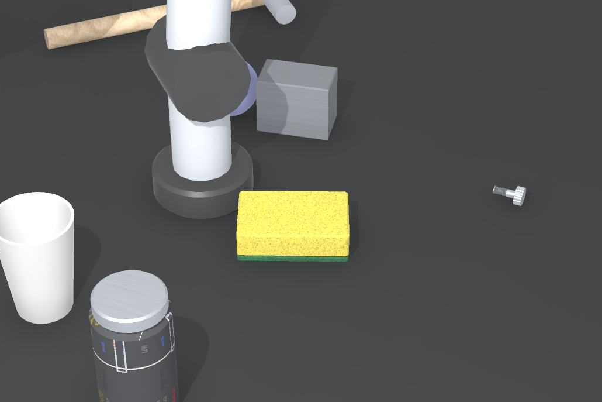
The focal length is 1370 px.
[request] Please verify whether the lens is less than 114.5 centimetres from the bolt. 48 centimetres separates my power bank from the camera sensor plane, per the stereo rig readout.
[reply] no
